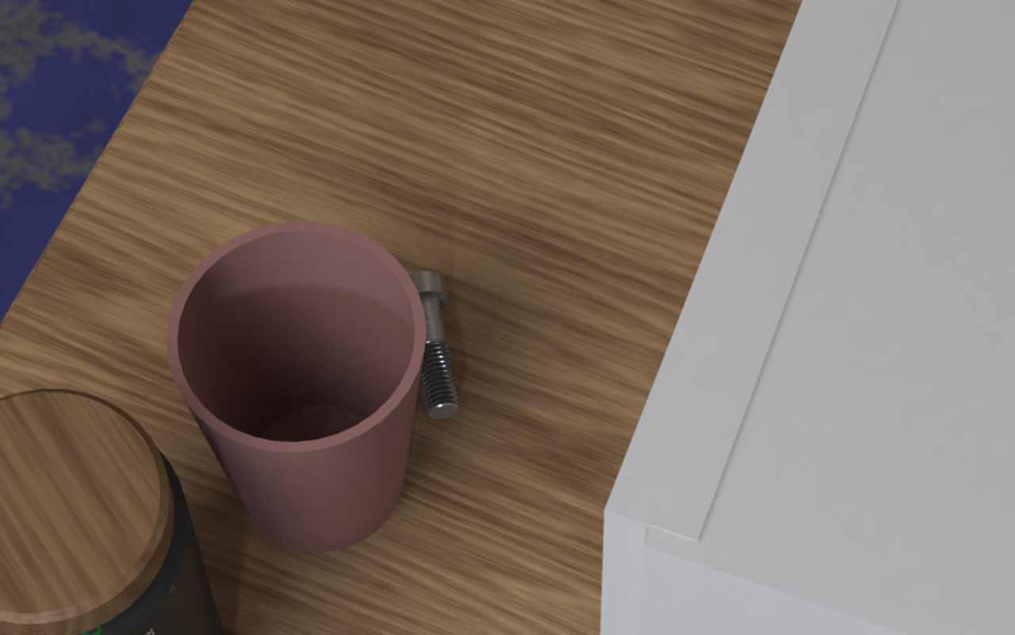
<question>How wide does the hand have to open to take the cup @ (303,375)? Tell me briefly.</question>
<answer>Width-wise, the cup @ (303,375) comes in at 6.7 cm.</answer>
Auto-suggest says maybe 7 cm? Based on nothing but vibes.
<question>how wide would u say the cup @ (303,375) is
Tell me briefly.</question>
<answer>Measured across, the cup @ (303,375) comes to 6.7 cm.</answer>
